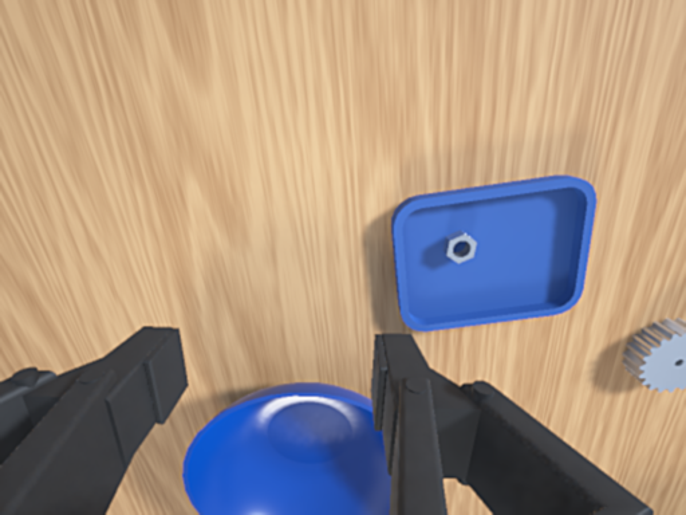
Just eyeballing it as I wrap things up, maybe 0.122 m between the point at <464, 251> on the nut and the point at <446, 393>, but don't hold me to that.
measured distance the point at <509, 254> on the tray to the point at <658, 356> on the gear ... 0.129 m.
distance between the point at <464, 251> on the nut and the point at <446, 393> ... 0.14 m.
